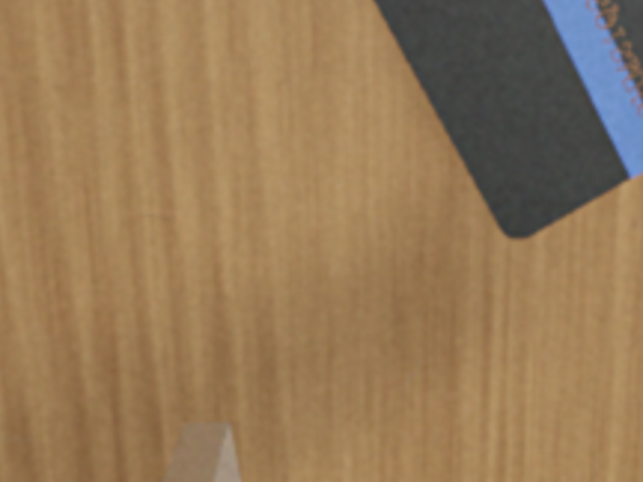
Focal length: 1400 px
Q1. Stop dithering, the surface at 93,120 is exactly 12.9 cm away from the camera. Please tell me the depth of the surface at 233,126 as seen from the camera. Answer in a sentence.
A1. The camera is 13.1 cm from the surface at 233,126.

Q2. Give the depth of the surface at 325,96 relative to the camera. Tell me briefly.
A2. 13.1 cm.

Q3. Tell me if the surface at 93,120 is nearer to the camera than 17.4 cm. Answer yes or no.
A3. Yes

